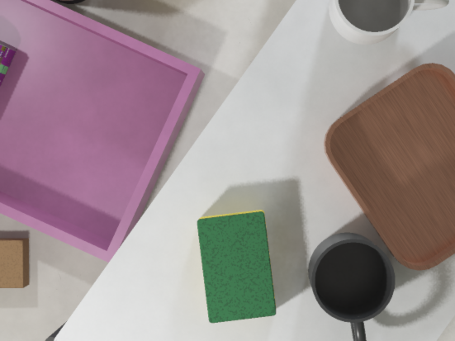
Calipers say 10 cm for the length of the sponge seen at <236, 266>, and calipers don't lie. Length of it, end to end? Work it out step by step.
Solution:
Actual span = 10.0 cm, as given
No estimate is needed, so the answer is 10.0 cm.
